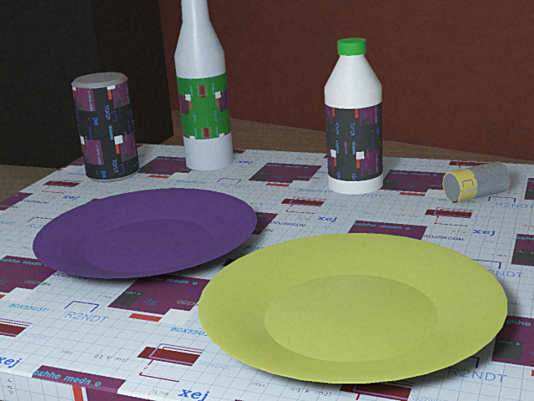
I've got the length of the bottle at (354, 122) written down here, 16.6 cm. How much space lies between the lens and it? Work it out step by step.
Physical size = 16.6 cm, as given
Opposite edges: (352, 38), (354, 194)
Size in pixels = √((354 - 352)² + (194 - 38)²) = 156 px
Focal length ≈ 780 px
Depth = focal length · physical size / size in pixels = 780 · 16.6 / 156 = 83.0 cm
